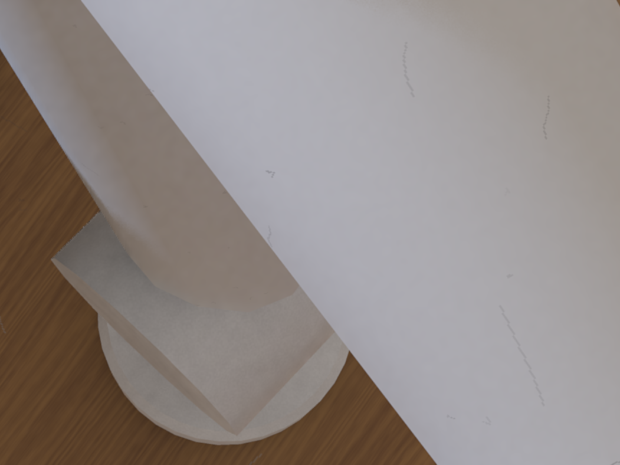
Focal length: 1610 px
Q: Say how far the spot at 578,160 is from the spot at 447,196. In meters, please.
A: 0.019 meters.
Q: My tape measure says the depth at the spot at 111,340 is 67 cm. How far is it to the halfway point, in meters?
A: 0.335 meters.
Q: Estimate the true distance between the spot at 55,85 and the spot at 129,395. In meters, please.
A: 0.346 meters.
